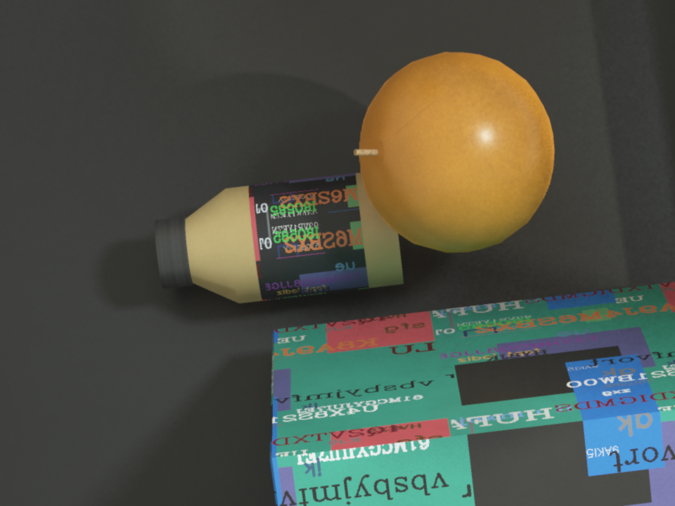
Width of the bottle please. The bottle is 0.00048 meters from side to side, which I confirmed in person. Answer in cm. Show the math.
0.00048 meters can't be right, so I'll go by the picture.
Depth ≈ 120.2 cm
Edges: (270, 183), (283, 298)
Size in the image = √((283 − 270)² + (298 − 183)²) = 116 px
Focal length ≈ 2800 px
Physical size = depth × size in the image / focal length = 120.2 × 116 / 2800 = 5.0 cm
